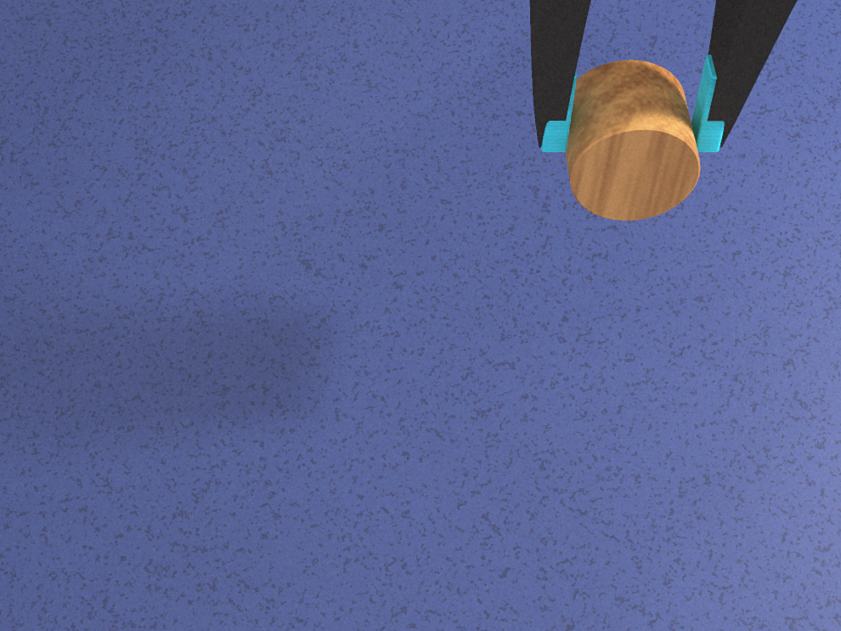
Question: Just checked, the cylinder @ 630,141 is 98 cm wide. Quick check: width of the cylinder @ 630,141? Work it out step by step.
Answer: 98 cm can't be right, so I'll go by the picture.
Distance ≈ 50.3 cm
Edges: (567, 150), (693, 129)
Size in the image = sqrt((693 - 567)^2 + (150 - 129)^2) = 128 px
Focal length ≈ 1650 px
Real size = distance * size in the image / focal length = 50.3 * 128 / 1650 = 3.9 cm
